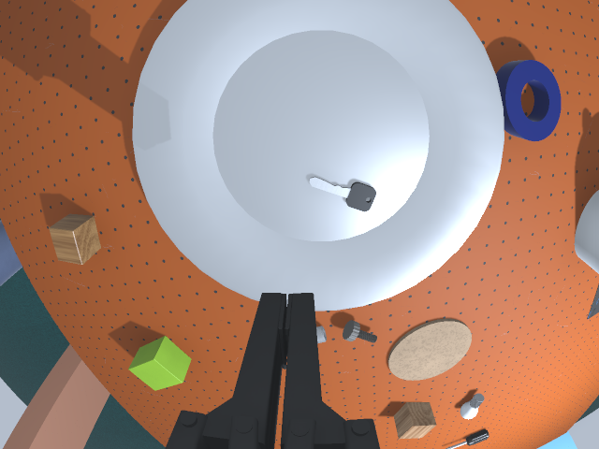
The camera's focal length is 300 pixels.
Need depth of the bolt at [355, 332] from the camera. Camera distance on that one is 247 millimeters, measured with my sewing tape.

247 millimeters

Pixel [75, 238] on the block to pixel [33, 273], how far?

160 millimeters

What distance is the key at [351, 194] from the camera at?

205 millimeters

